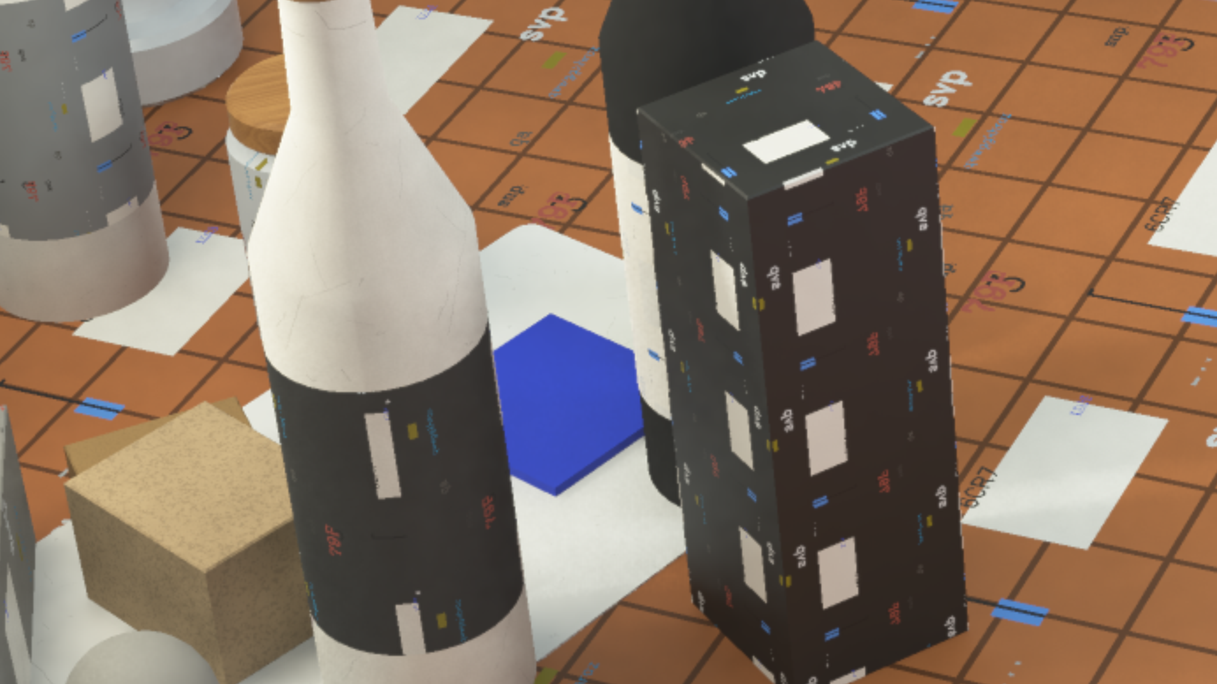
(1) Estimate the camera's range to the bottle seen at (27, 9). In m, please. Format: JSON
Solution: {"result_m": 1.61}
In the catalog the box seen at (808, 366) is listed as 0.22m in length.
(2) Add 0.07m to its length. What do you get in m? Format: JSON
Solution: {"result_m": 0.29}
